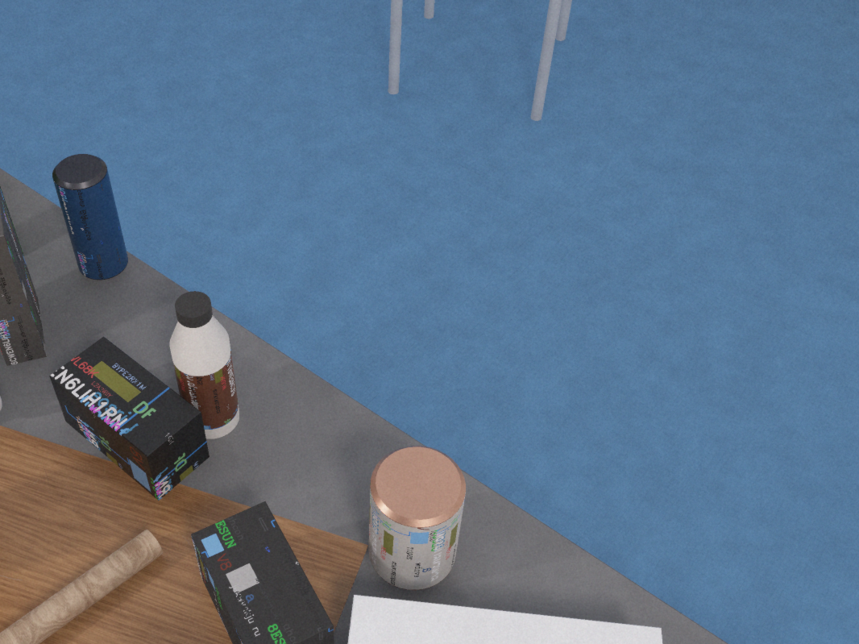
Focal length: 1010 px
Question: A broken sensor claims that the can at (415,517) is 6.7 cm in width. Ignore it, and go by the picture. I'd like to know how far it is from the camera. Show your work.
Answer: True size ≈ 7.1 cm
Endpoints: (369, 516), (461, 519)
Apparent size = √((461 − 369)² + (519 − 516)²) = 92 px
Depth = focal length × true size ÷ apparent size = 1010 × 7.1 ÷ 92 = 77.9 cm
